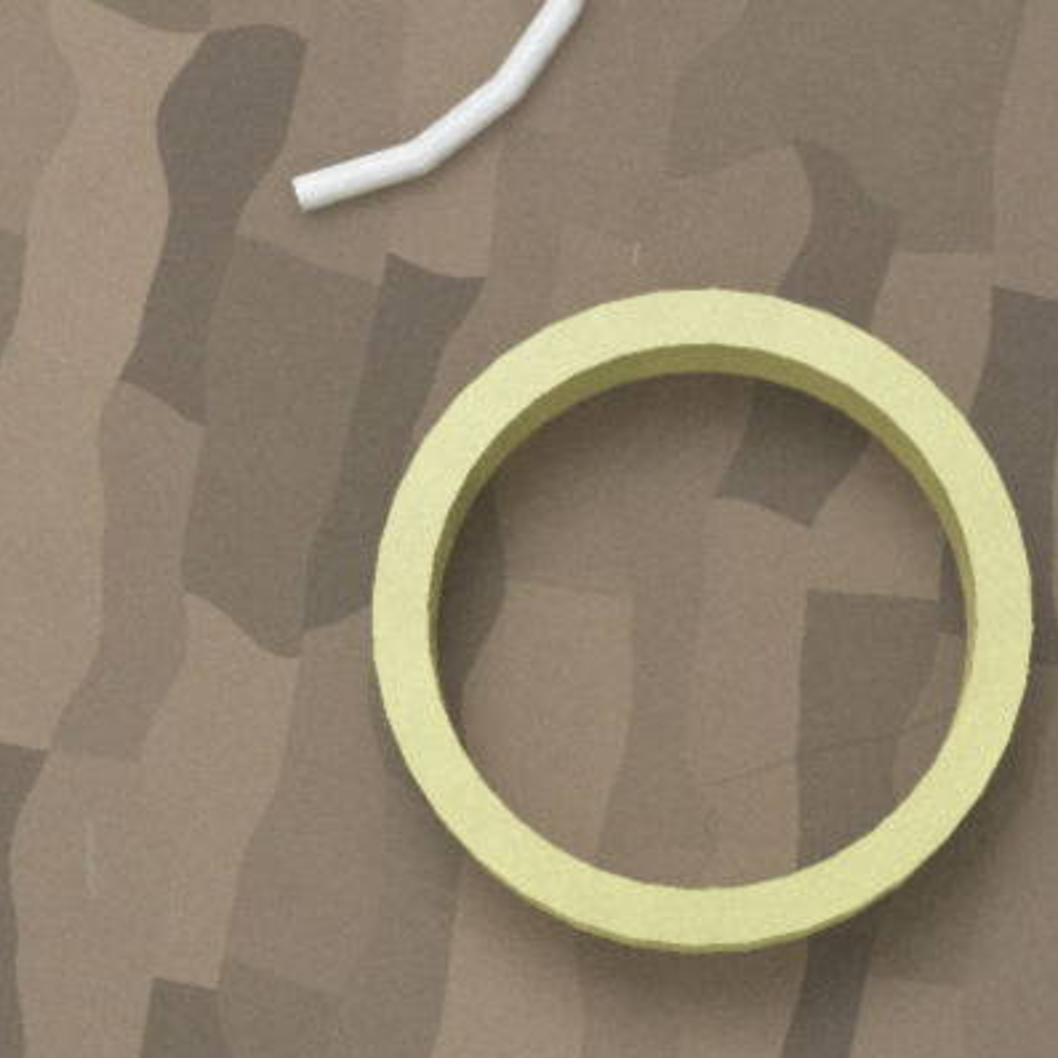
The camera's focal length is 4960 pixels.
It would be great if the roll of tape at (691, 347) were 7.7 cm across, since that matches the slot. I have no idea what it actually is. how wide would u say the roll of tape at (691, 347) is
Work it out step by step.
Depth ≈ 68.4 cm
Edge pixels: (469, 385), (935, 851)
Size in pixels = √((935 - 469)² + (851 - 385)²) = 659 px
True size = depth · size in pixels / focal length = 68.4 · 659 / 4960 = 9.1 cm
